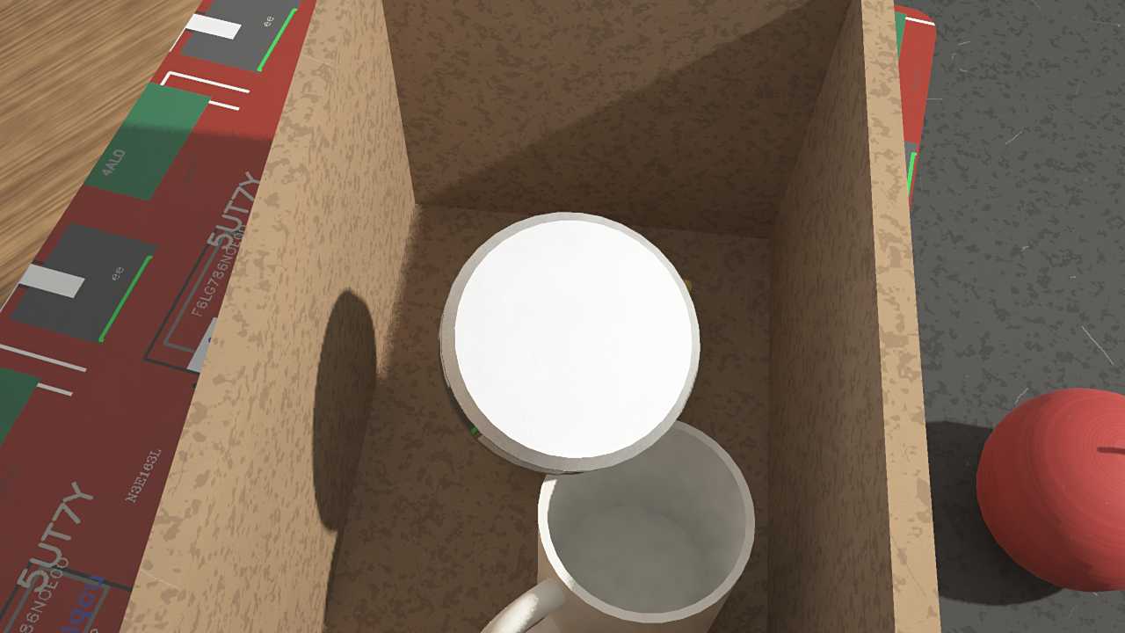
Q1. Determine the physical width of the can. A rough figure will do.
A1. 0.08 m

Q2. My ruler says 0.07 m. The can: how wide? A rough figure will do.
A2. 0.07 m

